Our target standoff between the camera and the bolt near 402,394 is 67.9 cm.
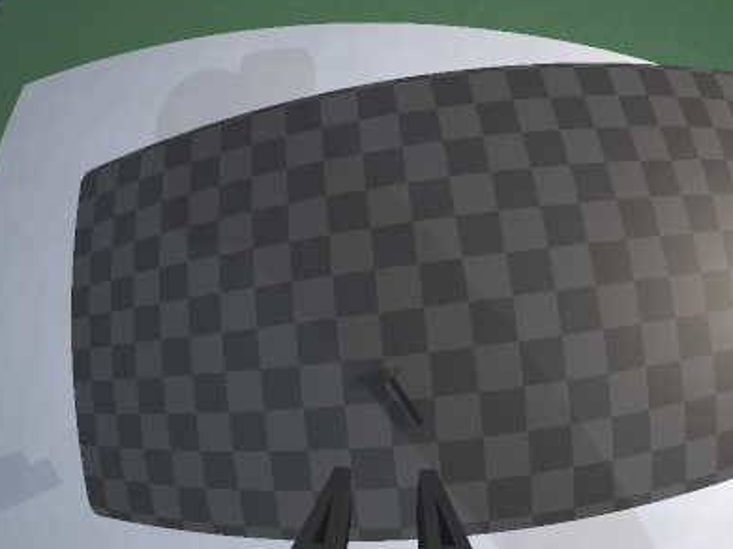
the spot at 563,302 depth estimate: 20.9 cm
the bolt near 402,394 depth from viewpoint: 20.9 cm
